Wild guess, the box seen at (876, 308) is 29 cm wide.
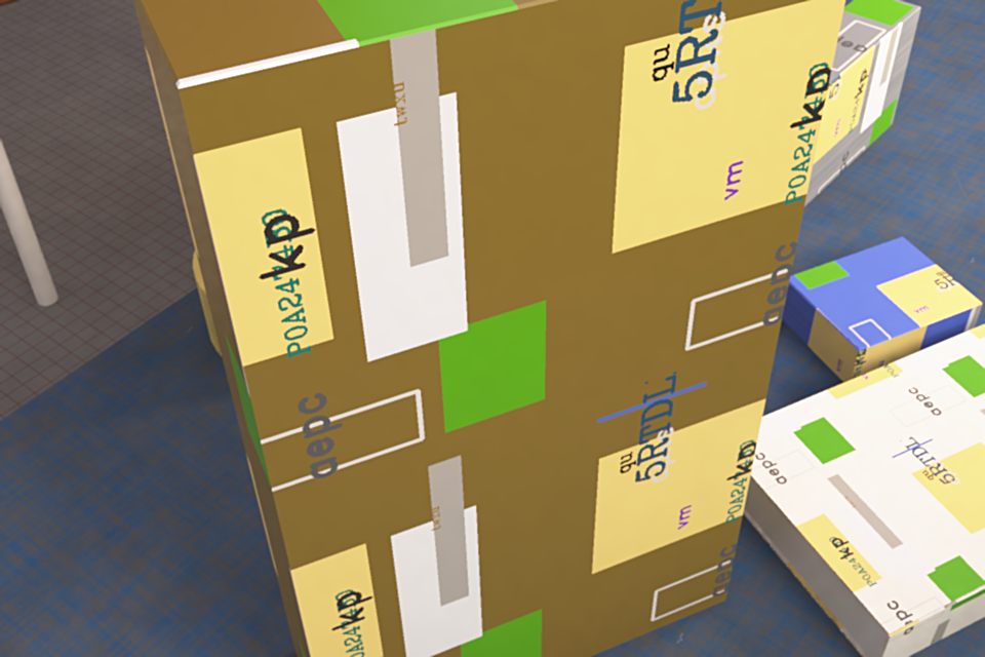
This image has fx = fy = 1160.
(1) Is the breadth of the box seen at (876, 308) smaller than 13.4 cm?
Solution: yes
